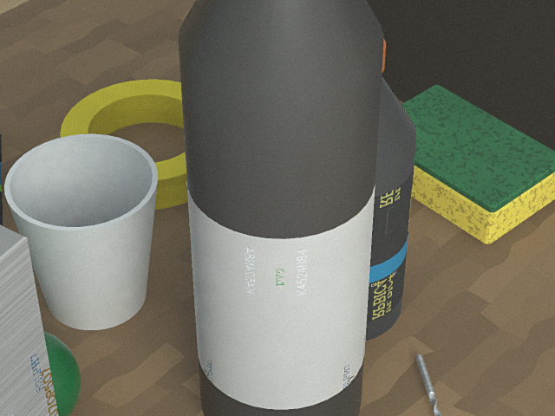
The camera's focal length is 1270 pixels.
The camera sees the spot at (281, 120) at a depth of 0.516 m.
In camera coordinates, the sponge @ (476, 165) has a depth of 0.792 m.
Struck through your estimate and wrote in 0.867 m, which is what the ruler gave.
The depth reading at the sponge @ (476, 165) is 0.867 m.
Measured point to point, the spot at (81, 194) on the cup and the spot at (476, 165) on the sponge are 0.268 m apart.
